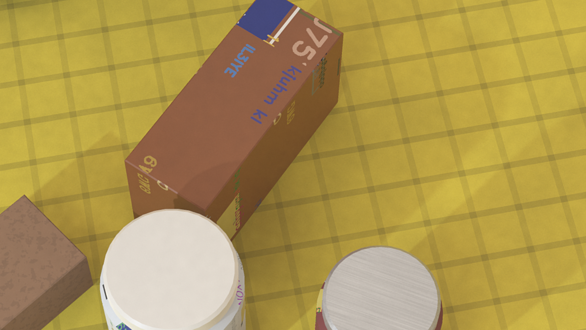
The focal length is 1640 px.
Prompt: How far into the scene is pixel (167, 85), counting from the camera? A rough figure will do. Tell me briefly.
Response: Measured from the camera, pixel (167, 85) is 112 cm away.

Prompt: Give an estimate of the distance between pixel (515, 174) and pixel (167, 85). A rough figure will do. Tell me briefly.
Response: Taking depth into account, pixel (515, 174) and pixel (167, 85) are 24 cm apart.

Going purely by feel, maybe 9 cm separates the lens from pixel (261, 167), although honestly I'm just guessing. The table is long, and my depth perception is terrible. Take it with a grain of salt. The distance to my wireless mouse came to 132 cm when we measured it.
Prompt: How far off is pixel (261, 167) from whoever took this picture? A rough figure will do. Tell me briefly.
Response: The range from the camera to pixel (261, 167) is 104 cm.

